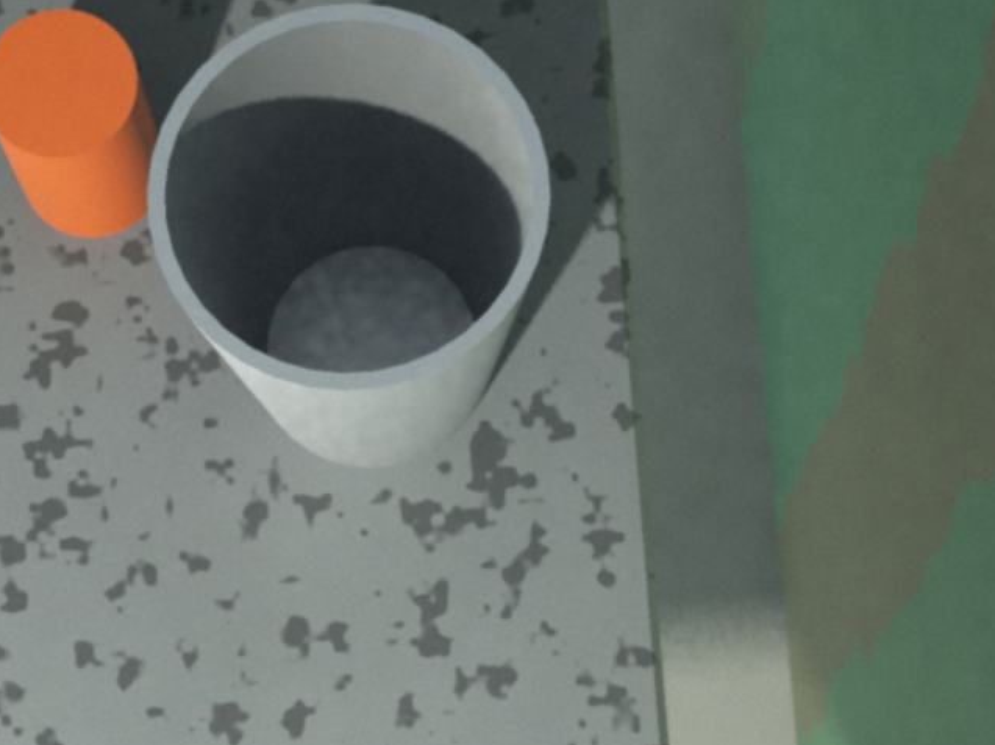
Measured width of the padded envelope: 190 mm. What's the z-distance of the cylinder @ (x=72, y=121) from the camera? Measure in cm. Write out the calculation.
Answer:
Actual size ≈ 2.9 cm
Edges: (3, 147), (145, 100)
Apparent size = √((145 - 3)² + (147 - 100)²) = 150 px
Focal length ≈ 3300 px
Depth = focal length · actual size / apparent size = 3300 · 2.9 / 150 = 63.8 cm
